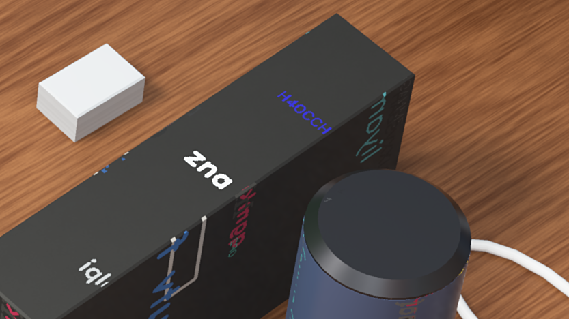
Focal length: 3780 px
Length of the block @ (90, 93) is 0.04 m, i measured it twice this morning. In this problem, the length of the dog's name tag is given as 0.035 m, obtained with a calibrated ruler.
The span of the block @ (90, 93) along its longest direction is 0.04 m.
